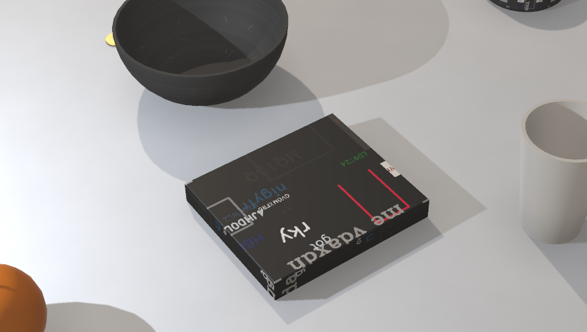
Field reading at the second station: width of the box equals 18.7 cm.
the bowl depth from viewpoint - 129.5 cm
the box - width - 18.7 cm
